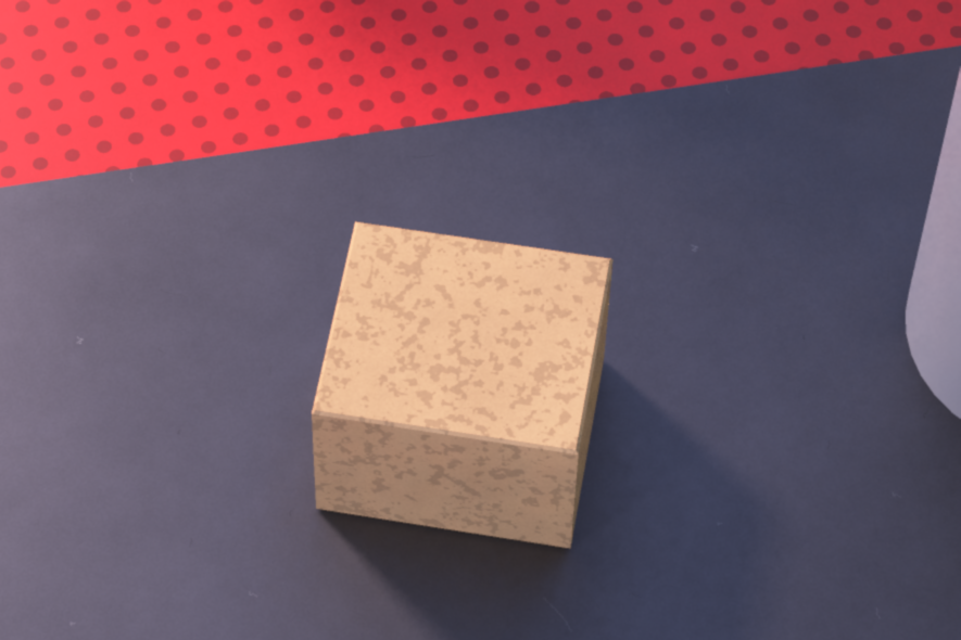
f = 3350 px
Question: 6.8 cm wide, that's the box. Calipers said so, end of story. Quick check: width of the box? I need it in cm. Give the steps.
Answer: Actual size ≈ 6.8 cm (your figure)
No estimate is needed, so the answer is 6.8 cm.
